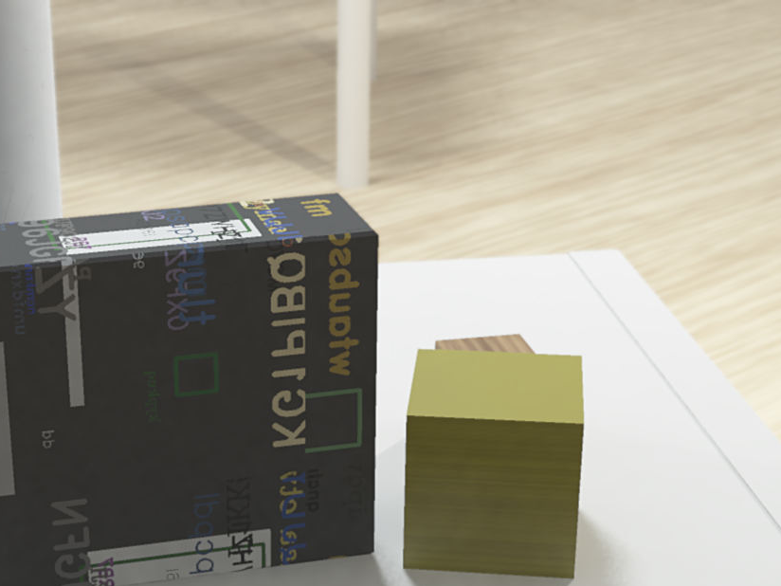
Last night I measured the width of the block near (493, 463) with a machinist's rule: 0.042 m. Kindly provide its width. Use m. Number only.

0.042

